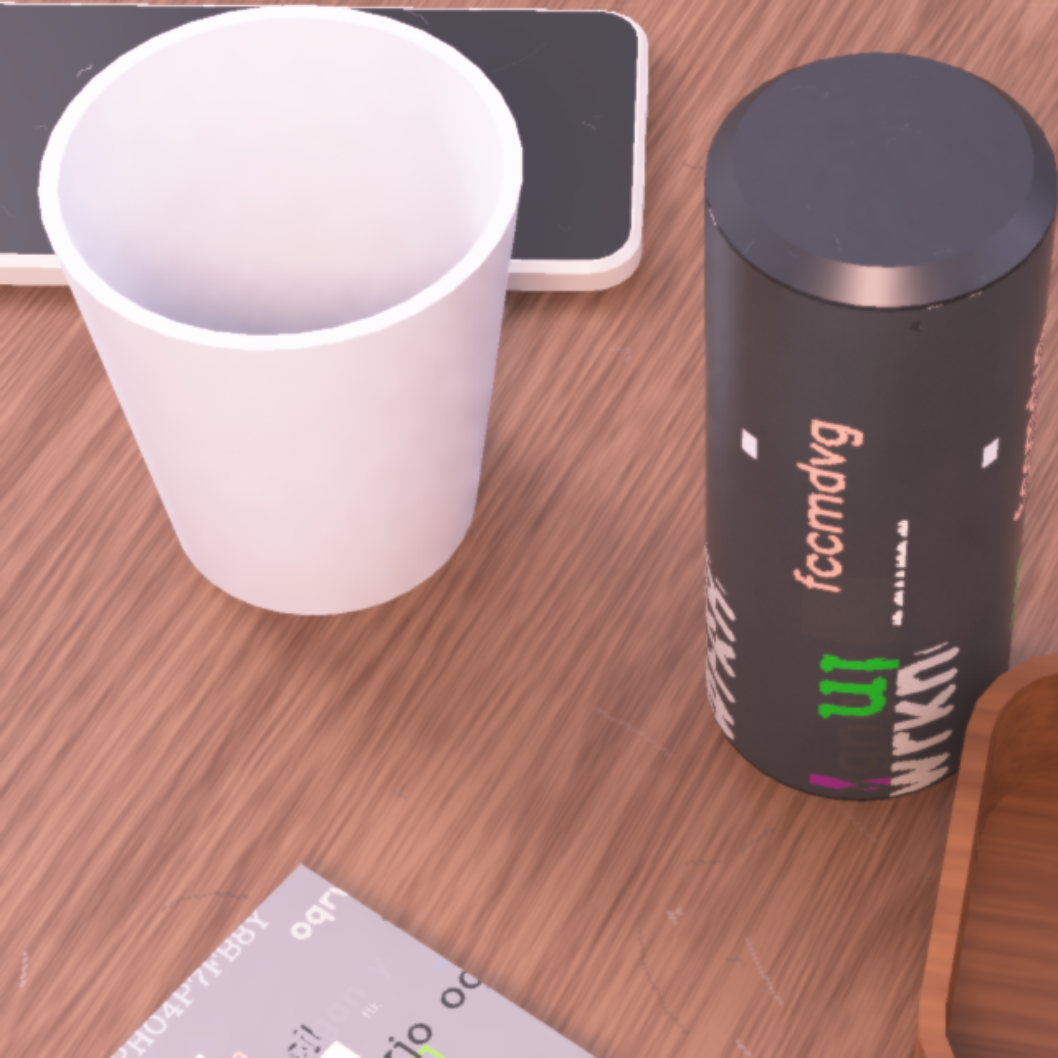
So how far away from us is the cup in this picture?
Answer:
655 mm
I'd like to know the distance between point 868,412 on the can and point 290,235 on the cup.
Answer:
158 mm
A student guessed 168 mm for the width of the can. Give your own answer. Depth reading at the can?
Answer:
540 mm
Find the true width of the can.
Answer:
52 mm
